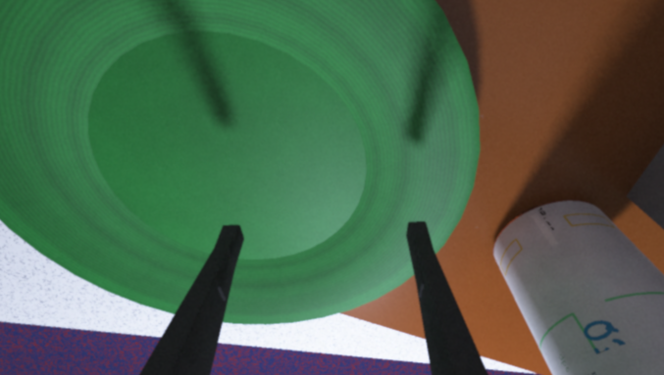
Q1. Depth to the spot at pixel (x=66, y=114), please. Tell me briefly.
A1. 14.9 cm, roughly.

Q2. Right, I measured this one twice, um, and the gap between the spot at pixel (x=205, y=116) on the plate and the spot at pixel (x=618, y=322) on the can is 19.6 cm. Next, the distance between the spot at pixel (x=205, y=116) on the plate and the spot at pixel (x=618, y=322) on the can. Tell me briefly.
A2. Based on your figure, 19.6 cm.

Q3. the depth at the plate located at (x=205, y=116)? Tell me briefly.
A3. 15.1 cm.

